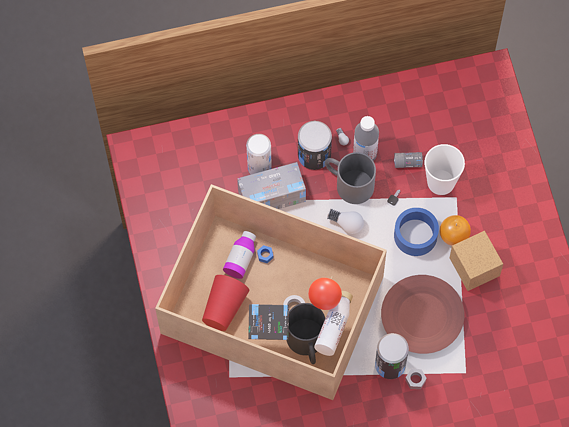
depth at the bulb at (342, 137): 14.4 feet
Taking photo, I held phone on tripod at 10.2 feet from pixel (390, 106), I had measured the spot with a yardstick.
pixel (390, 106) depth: 10.2 feet
